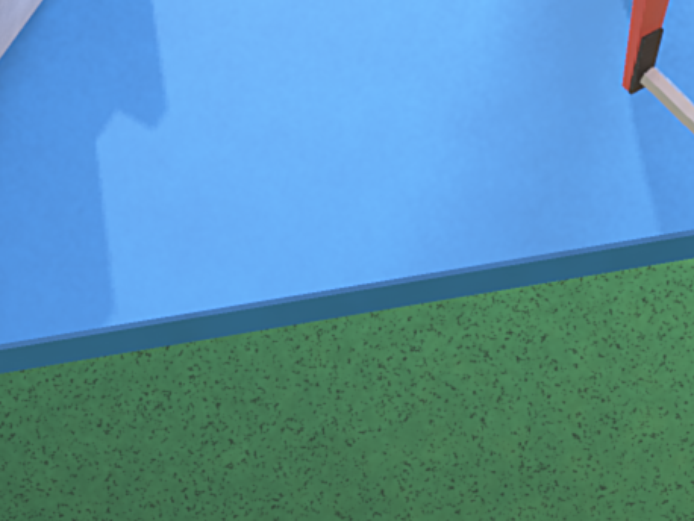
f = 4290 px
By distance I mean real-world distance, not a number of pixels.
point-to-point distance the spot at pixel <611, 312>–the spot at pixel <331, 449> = 0.23 metres
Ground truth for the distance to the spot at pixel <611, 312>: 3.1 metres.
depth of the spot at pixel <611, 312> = 3.1 metres
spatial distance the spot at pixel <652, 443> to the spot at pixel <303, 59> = 1 metre
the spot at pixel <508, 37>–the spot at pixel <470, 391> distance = 0.98 metres
